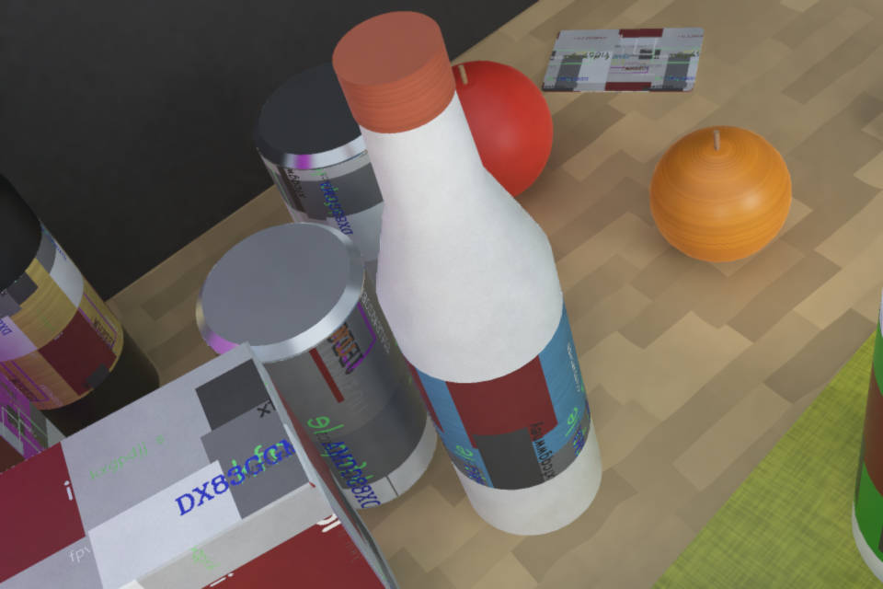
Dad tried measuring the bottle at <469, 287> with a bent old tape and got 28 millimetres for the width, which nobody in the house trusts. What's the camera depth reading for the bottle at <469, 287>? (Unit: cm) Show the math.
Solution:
Real size ≈ 5.8 cm
Edges: (383, 310), (547, 236)
Size in pixels = √((547 − 383)² + (310 − 236)²) = 180 px
Focal length ≈ 1050 px
Distance = focal length × real size / size in pixels = 1050 × 5.8 / 180 = 33.8 cm
